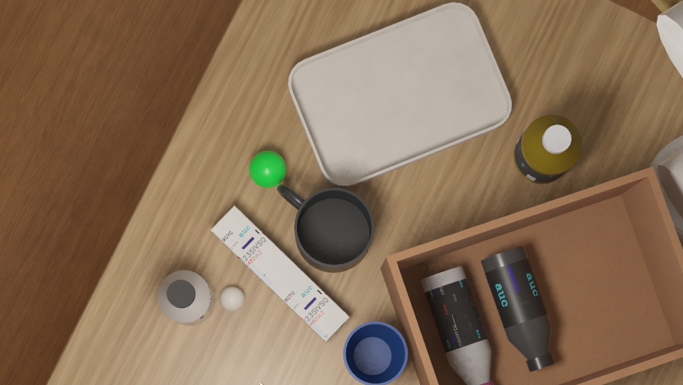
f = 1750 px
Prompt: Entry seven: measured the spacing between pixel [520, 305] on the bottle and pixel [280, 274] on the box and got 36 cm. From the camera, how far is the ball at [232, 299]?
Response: Roughly 262 cm

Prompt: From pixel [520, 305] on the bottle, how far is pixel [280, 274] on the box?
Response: 36 cm

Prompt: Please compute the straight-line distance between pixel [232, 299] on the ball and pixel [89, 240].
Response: Roughly 99 cm

